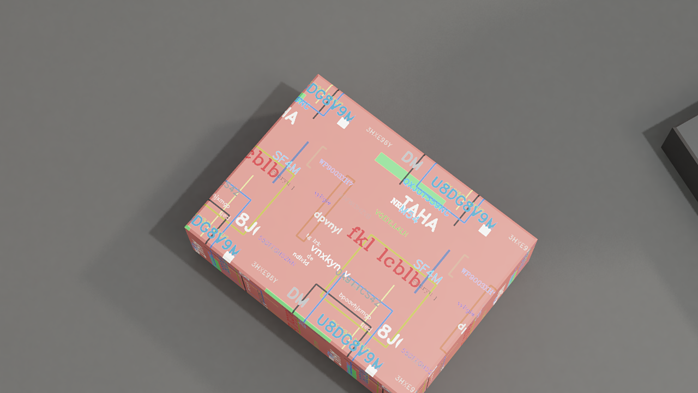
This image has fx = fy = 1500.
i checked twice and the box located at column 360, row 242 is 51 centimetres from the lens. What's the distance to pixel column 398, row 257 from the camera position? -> 50.8 centimetres
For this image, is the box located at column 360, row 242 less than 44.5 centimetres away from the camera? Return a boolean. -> false
